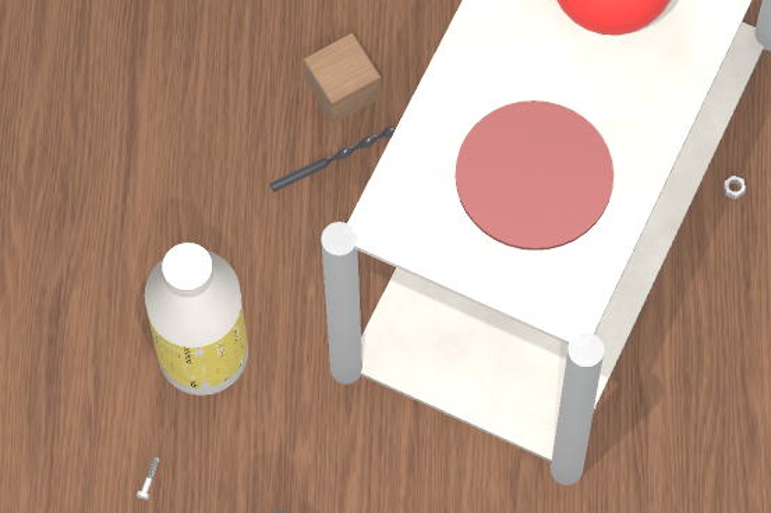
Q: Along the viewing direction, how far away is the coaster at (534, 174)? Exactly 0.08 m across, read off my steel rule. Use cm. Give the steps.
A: Actual size = 8.0 cm (given)
Edges: (456, 175), (612, 175)
Size in pixels = 612 - 456 = 156 px
Focal length ~ 3160 px
Distance from the camera = focal length * actual size / size in pixels = 3160 * 8.0 / 156 = 162.1 cm
